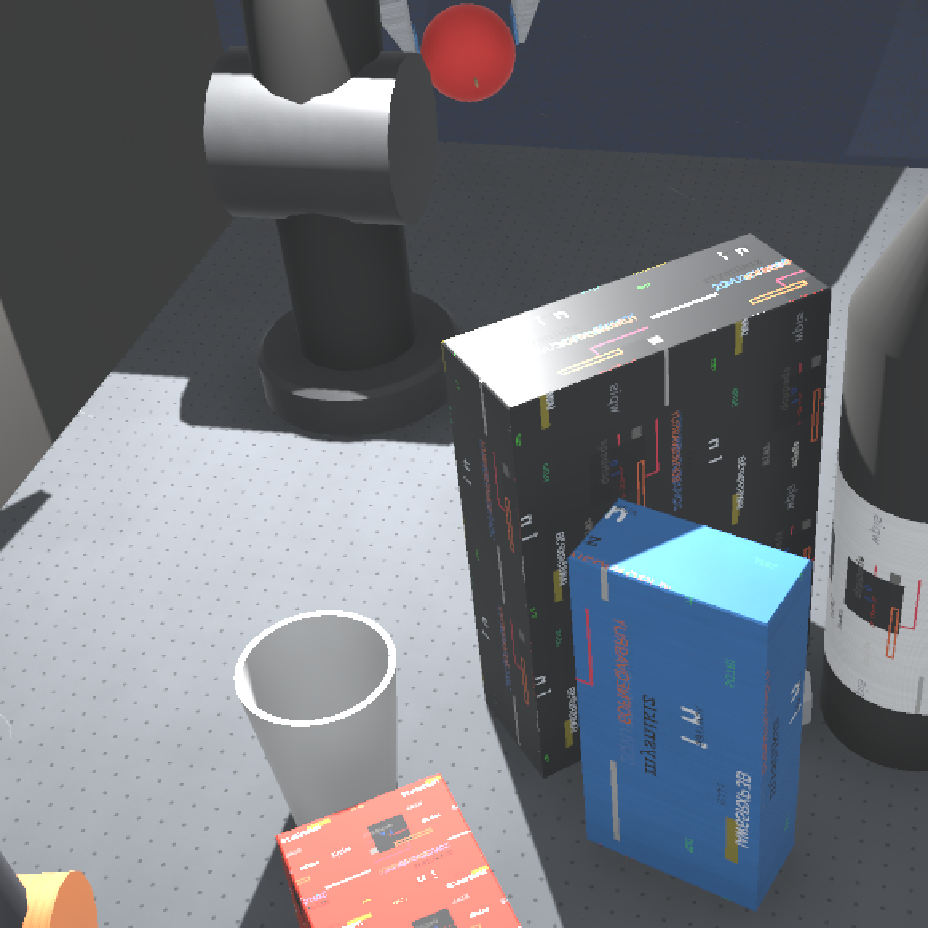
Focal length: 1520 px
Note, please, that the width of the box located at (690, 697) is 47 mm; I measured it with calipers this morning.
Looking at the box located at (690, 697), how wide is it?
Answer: 47 mm
